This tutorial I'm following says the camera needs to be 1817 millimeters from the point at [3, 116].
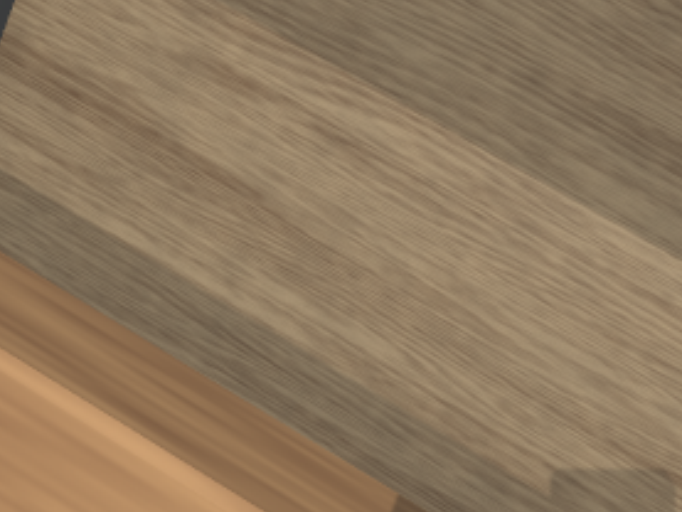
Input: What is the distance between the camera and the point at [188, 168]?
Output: 1196 millimeters
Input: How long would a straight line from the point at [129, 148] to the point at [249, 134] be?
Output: 169 millimeters
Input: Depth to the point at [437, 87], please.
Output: 1059 millimeters
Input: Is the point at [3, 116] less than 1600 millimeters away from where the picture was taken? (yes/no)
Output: yes
